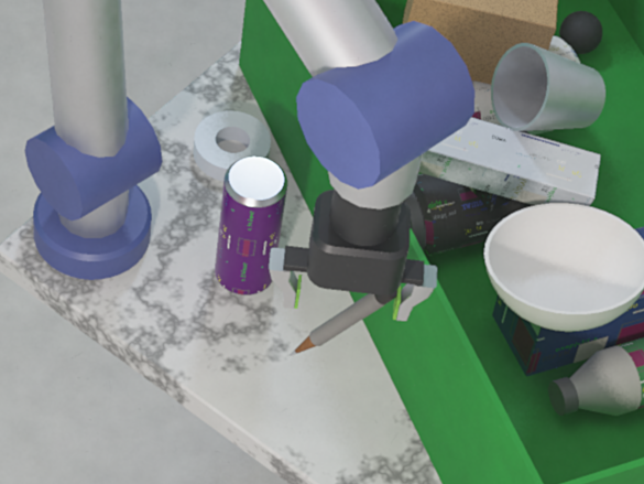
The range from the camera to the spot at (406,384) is 159 cm.
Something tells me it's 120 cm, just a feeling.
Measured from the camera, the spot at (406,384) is 159 cm away.
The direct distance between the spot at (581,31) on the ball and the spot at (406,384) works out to 45 cm.
